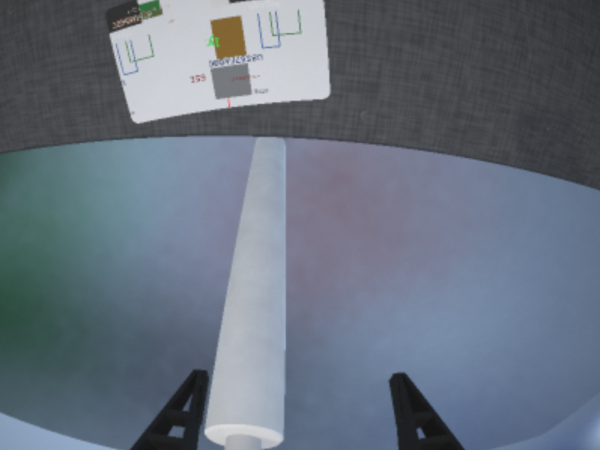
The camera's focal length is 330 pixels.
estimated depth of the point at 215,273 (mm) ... 1271
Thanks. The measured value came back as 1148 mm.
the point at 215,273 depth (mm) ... 1148
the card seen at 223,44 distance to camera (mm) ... 103
